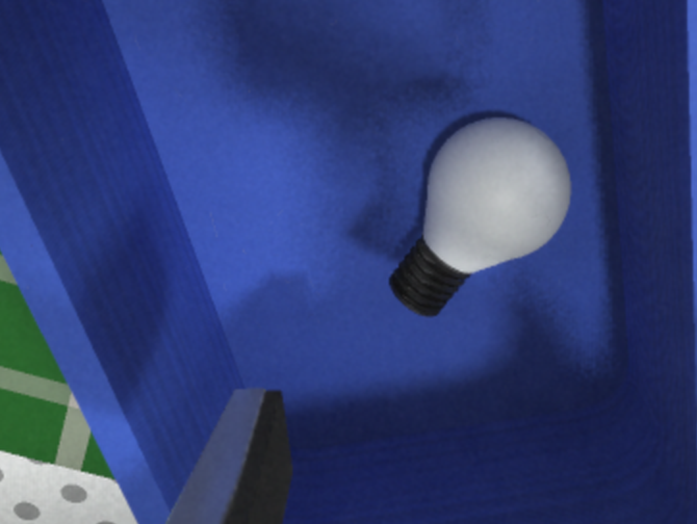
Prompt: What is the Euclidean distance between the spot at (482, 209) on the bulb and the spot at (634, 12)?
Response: roughly 3.8 centimetres

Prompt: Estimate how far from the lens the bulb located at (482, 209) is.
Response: roughly 12.4 centimetres

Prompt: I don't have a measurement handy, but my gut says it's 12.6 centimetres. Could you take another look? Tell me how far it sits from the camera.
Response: roughly 12.4 centimetres

